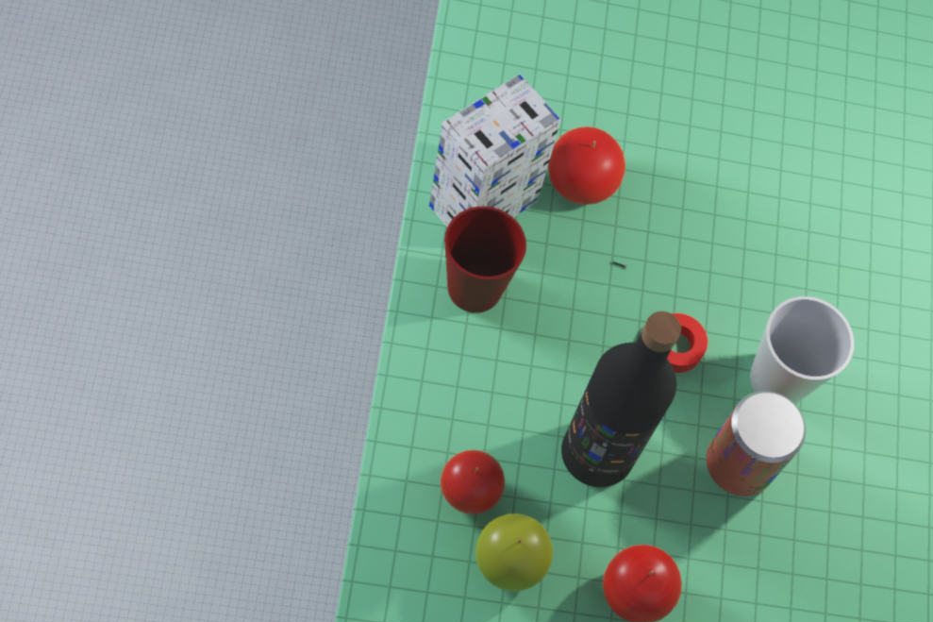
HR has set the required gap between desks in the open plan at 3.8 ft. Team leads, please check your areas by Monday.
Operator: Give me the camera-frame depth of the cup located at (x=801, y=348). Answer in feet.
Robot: Around 5.2 ft
